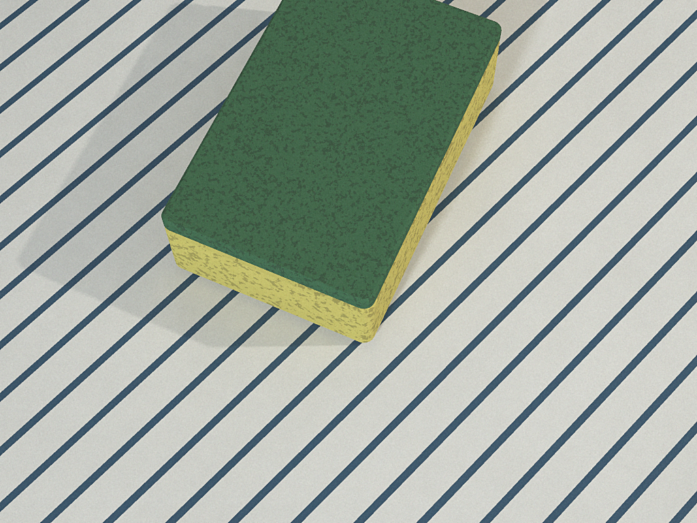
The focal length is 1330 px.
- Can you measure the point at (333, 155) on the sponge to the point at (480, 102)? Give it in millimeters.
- It comes to 63 mm.
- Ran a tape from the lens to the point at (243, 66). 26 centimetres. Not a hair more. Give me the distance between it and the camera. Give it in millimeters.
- I'll go with the given 260 mm.
